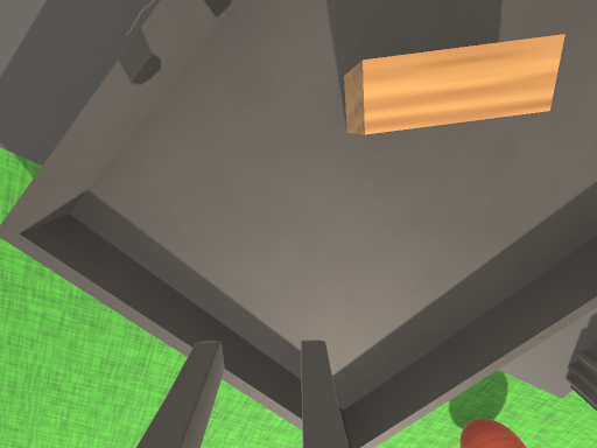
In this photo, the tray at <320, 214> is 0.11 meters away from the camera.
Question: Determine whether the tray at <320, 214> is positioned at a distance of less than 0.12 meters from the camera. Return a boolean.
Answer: true

